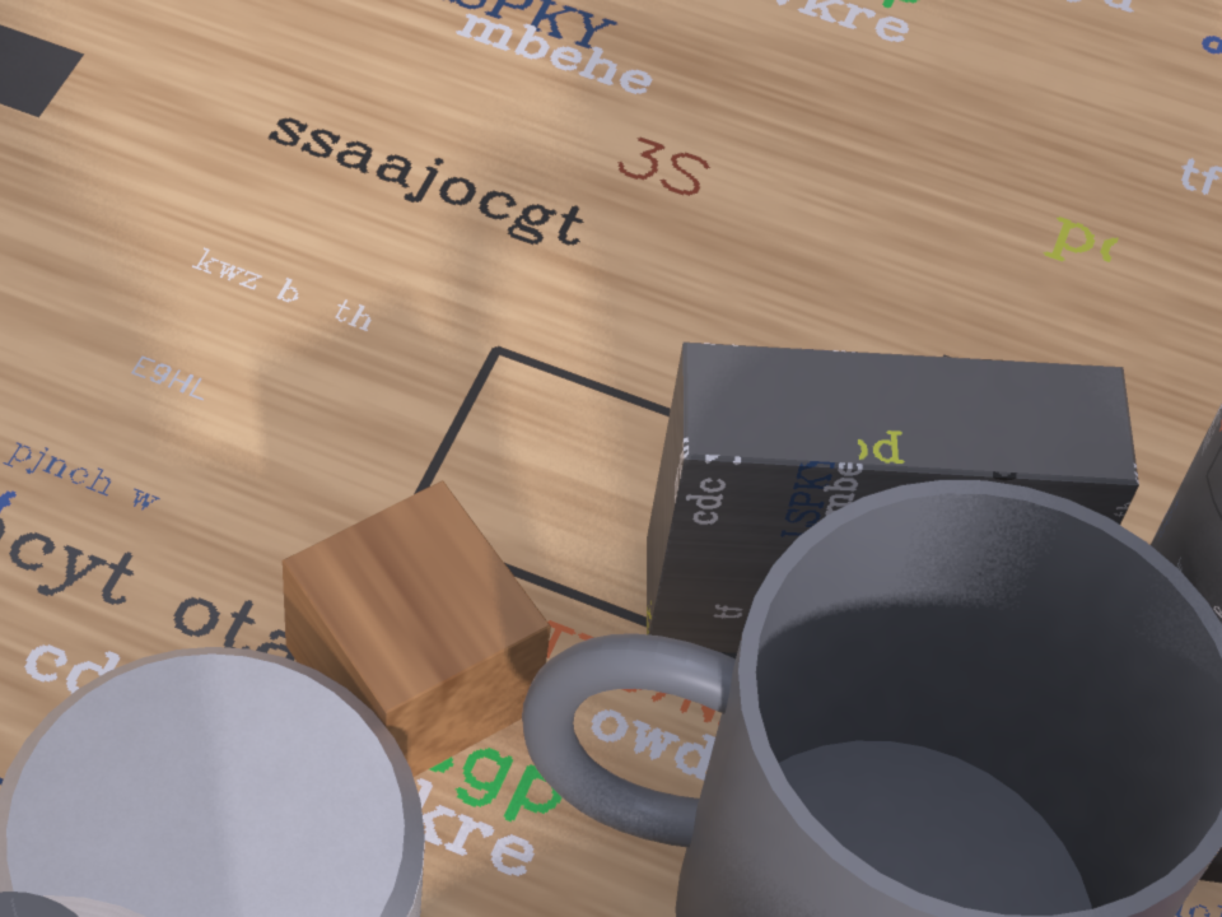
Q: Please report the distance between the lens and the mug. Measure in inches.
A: 20.1 inches
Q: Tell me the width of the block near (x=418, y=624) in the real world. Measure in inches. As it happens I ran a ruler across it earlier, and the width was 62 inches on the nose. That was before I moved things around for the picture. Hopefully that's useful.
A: About 1.7 inches, going by the photo. Is 62 inches a typo?
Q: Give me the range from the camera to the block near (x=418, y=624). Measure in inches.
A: 19.6 inches
